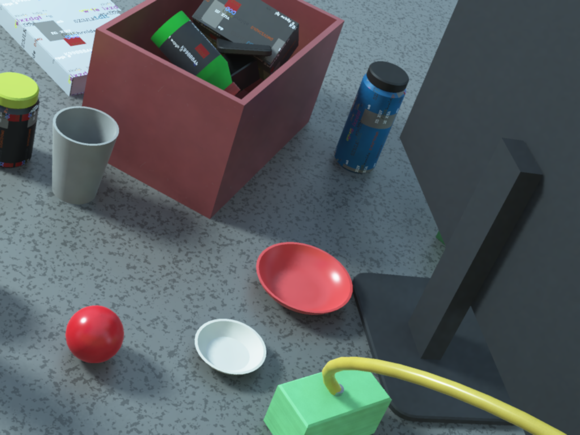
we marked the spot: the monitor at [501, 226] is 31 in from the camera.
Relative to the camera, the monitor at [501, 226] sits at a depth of 31 in.
